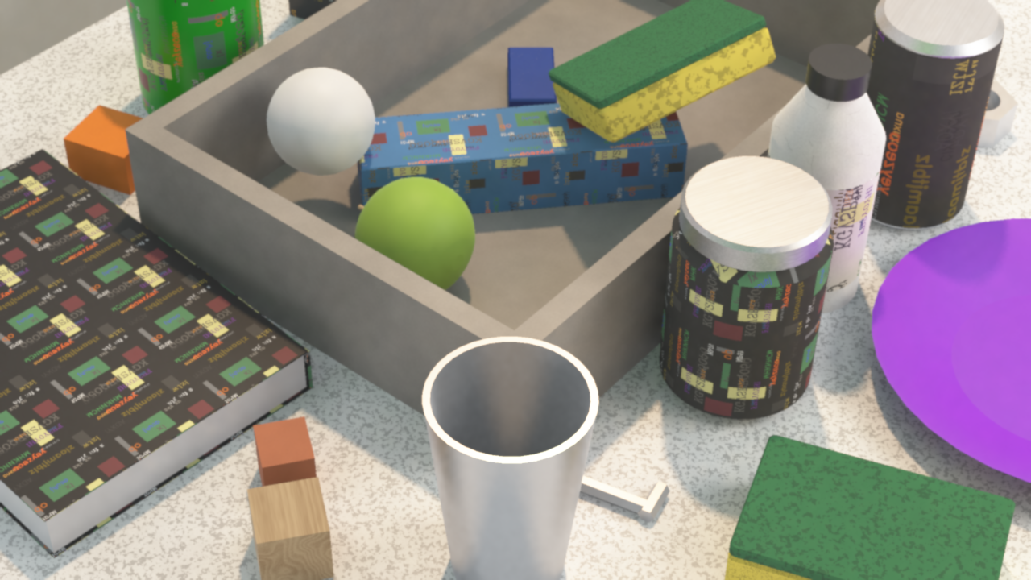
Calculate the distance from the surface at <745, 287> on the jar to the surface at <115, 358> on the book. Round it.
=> Approximately 30 centimeters
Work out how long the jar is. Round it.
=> Approximately 13 centimeters
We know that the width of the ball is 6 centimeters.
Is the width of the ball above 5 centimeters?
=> Yes
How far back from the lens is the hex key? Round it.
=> Approximately 89 centimeters
